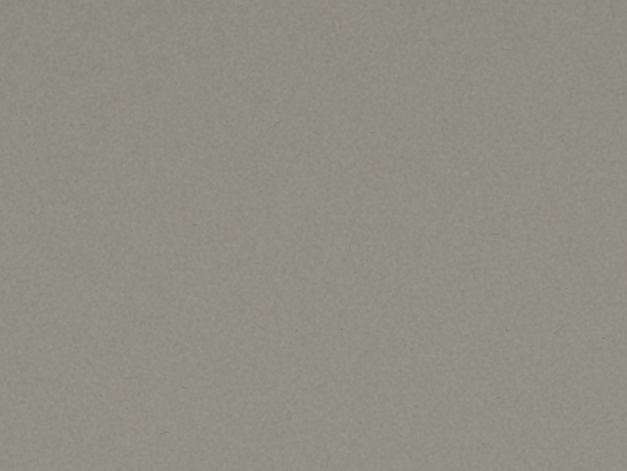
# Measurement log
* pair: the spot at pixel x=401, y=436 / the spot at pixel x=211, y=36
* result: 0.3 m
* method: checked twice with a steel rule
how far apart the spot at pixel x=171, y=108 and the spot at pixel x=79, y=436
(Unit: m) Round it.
0.2 m
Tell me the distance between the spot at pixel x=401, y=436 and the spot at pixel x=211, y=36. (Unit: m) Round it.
0.3 m
